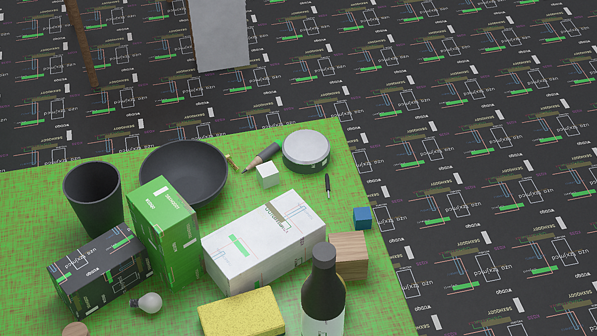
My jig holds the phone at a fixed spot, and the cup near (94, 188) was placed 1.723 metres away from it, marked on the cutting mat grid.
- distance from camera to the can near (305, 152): 1.831 metres.
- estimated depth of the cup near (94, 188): 1.723 metres.
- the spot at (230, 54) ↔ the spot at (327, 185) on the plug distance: 2.068 metres.
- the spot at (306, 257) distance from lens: 1.672 metres.
